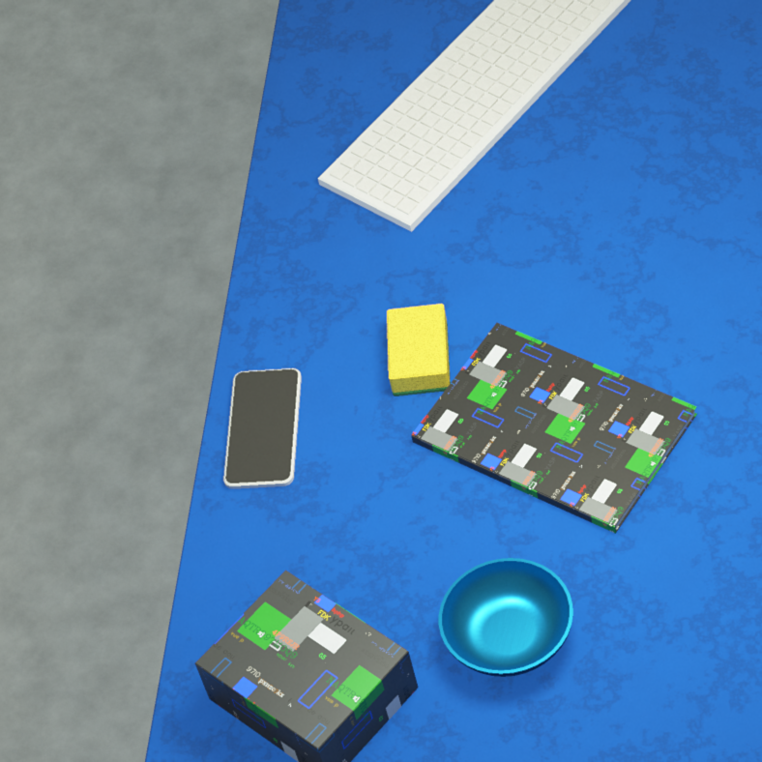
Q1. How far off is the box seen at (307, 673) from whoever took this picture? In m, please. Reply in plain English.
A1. The camera is 2.29 m from the box seen at (307, 673).

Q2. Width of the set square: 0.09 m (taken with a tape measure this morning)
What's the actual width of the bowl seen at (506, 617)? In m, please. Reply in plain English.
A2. About 0.13 m across.

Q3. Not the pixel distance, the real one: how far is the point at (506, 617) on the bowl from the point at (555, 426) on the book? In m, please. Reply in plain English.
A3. Roughly 0.22 m.

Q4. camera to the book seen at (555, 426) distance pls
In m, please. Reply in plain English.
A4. Looks like 2.5 m.

